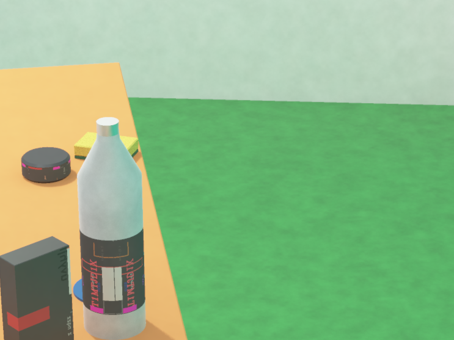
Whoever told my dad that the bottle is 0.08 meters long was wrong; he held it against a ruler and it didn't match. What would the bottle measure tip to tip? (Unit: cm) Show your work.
Depth: about 211.1 cm
Opposite edges: (106, 117), (116, 339)
Apparent size = sqrt((116 - 106)^2 + (339 - 117)^2) = 222 px
Focal length: about 1550 px
Actual size = depth * apparent size / focal length = 211.1 * 222 / 1550 = 30.2 cm
